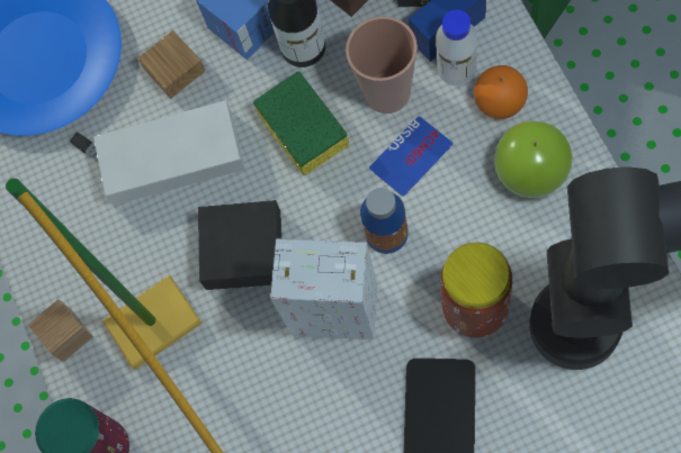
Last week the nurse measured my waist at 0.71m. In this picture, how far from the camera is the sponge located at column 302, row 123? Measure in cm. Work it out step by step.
Physical size ≈ 6.5 cm
Opposite edges: (278, 140), (324, 106)
Size in the image = √((324 − 278)² + (140 − 106)²) = 57 px
Focal length ≈ 1180 px
Distance = focal length × physical size ÷ size in the image = 1180 × 6.5 ÷ 57 = 134.6 cm
